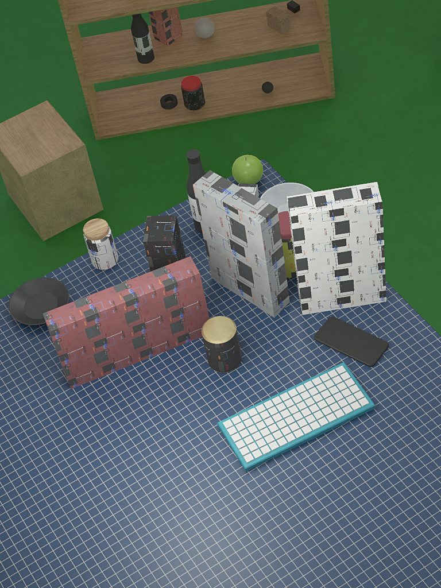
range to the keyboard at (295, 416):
2.6 meters
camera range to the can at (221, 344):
2.6 meters
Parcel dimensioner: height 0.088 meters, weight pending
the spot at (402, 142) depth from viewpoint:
4.4 meters
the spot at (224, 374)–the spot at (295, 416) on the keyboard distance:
0.2 meters
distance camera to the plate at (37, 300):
2.9 meters
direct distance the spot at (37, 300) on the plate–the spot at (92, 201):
1.5 meters
